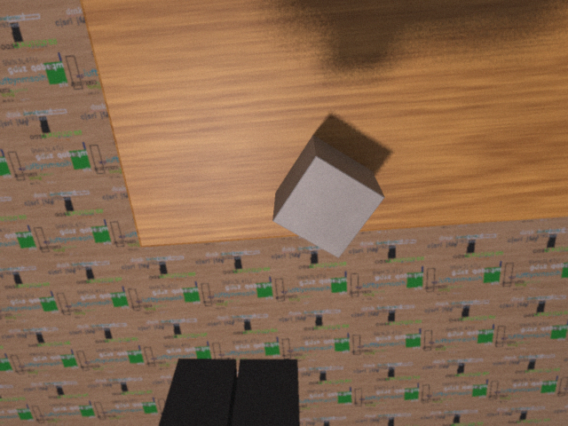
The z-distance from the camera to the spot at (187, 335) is 1.44m.
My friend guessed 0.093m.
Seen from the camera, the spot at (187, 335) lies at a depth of 1.44m.
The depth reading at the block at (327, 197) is 0.226m.
